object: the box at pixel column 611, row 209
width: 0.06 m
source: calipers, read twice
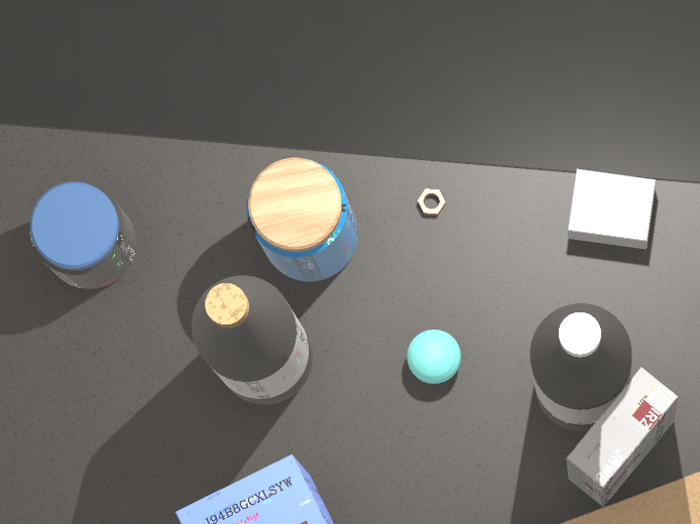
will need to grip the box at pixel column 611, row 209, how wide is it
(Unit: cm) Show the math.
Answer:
True size ≈ 6.0 cm (from the question)
No estimate is needed, so the answer is 6.0 cm.
